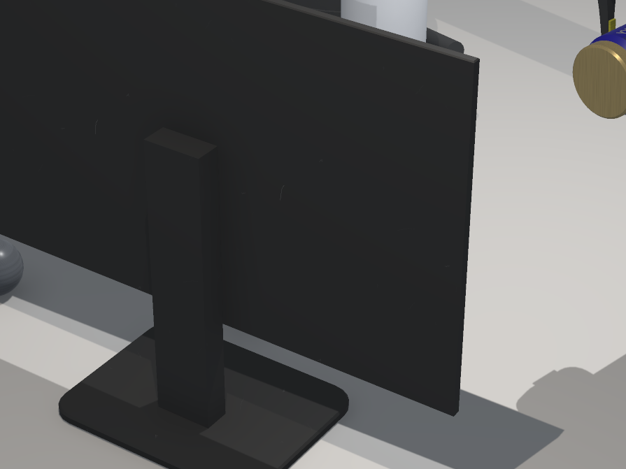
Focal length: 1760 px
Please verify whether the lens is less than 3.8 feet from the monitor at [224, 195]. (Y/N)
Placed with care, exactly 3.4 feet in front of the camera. Y.
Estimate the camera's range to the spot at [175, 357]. 3.6 feet.
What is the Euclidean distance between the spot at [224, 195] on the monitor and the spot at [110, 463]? 0.6 feet.
